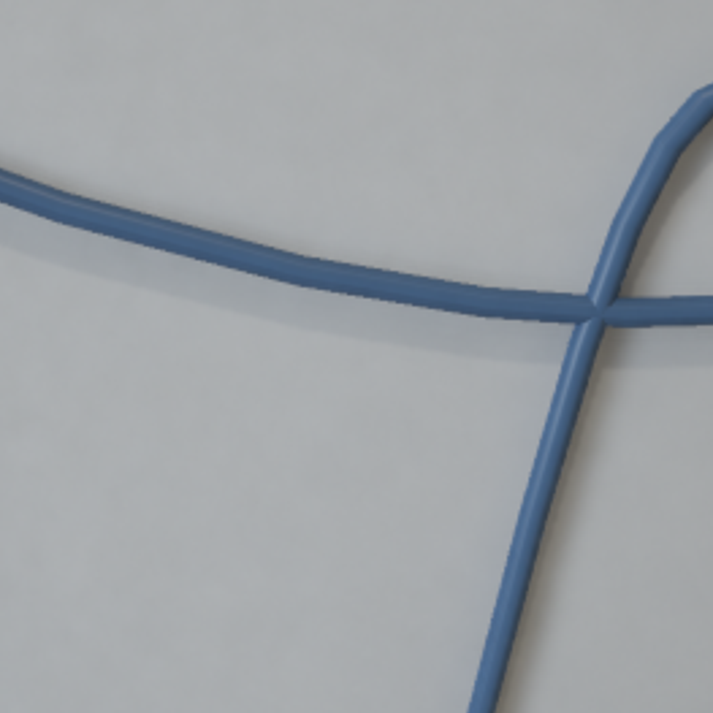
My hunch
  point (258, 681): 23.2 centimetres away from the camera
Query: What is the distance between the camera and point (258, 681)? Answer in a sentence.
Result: Point (258, 681) is at a depth of 29.2 centimetres.
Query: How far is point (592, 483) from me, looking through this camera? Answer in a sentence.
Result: The z-distance from the camera to point (592, 483) is 28.6 centimetres.
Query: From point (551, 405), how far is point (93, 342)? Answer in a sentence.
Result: Between point (551, 405) and point (93, 342), the distance is 10.5 centimetres.
